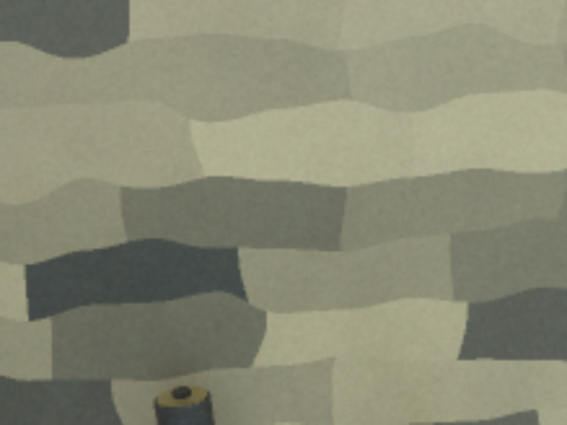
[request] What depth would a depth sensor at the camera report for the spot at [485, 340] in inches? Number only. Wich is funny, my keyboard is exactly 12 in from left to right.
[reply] 6.9
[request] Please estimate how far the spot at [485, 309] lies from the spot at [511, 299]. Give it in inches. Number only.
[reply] 0.2
